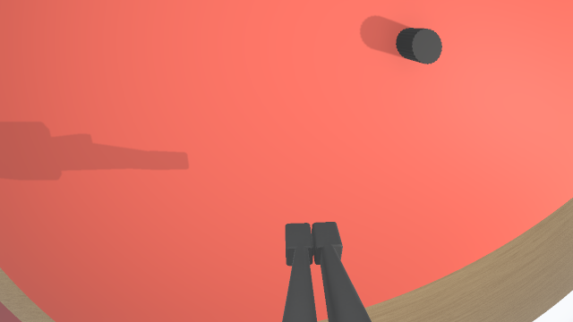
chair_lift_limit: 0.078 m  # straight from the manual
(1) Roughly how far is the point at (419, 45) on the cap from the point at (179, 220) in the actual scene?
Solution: 0.181 m
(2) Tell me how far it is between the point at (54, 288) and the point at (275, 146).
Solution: 0.347 m
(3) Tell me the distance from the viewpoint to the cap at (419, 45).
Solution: 0.11 m
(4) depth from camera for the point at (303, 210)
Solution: 0.174 m
